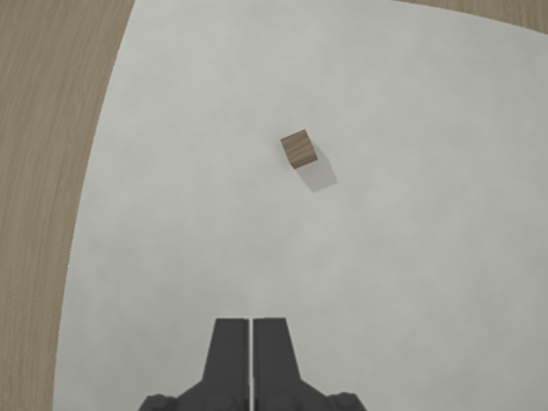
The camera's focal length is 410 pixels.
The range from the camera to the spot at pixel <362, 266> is 13.3 in.
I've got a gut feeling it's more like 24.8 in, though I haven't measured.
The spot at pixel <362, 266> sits 13.3 in from the camera.
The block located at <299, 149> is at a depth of 13.3 in.
